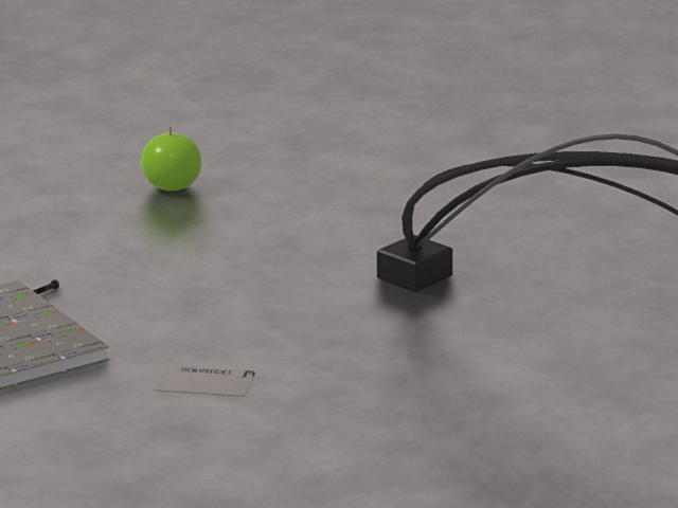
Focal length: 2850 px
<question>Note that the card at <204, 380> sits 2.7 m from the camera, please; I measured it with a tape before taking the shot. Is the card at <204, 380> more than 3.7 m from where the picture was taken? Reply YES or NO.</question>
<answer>NO</answer>
